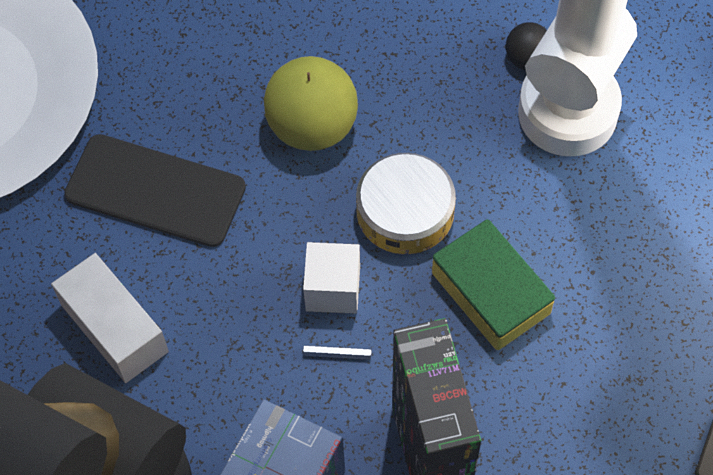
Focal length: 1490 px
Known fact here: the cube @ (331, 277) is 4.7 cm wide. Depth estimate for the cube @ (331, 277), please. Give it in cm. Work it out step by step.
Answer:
Actual size = 4.7 cm, as given
Edge pixels: (304, 276), (358, 279)
Apparent size = sqrt((358 - 304)^2 + (279 - 276)^2) = 54 px
Depth = focal length * actual size / apparent size = 1490 * 4.7 / 54 = 129.7 cm
